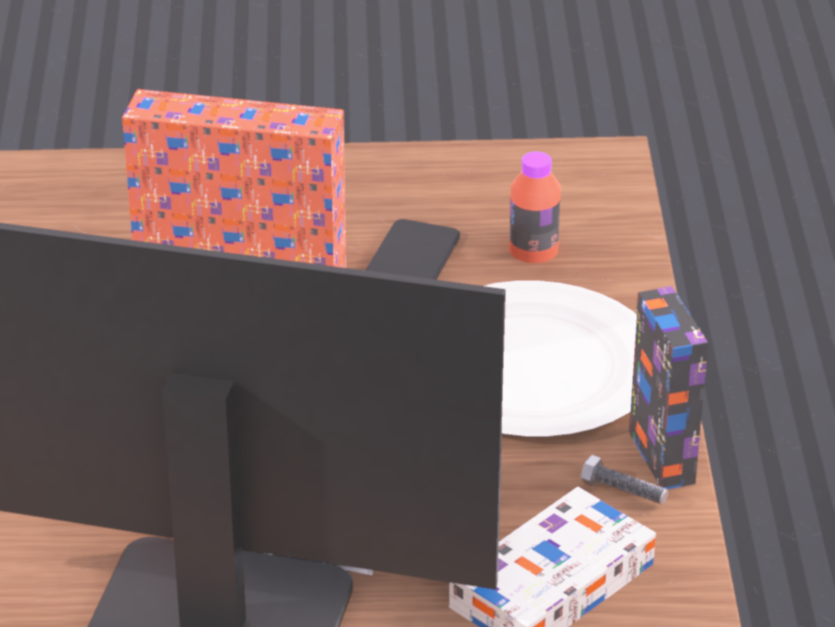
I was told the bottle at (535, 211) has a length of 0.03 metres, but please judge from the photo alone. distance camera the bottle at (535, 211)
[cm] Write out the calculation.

Actual size ≈ 12.2 cm
Edge pixels: (532, 262), (537, 152)
Size in the image = sqrt((537 - 532)^2 + (262 - 152)^2) = 110 px
Focal length ≈ 2600 px
Distance from the camera = focal length * actual size / size in the image = 2600 * 12.2 / 110 = 288.4 cm
